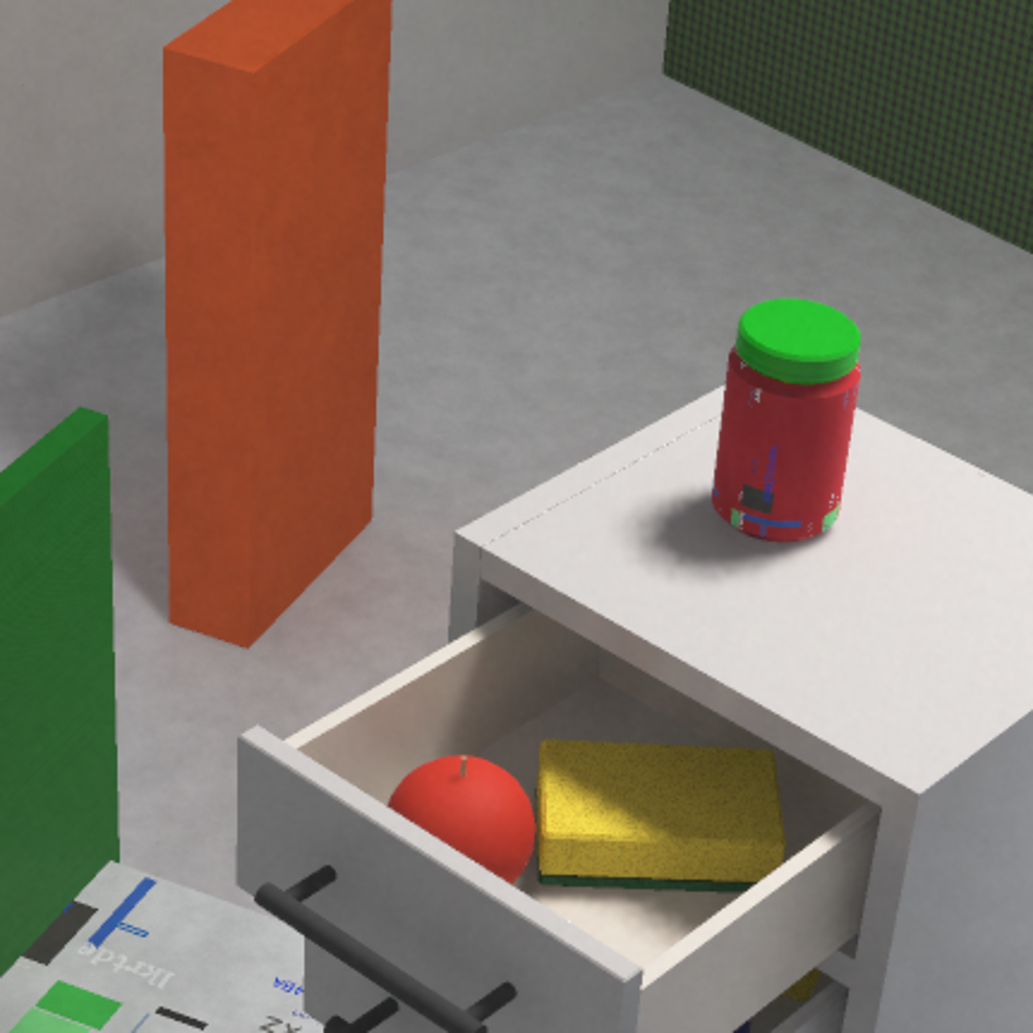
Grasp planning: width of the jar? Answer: 0.06 m
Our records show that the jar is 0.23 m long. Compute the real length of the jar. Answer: 0.23 m
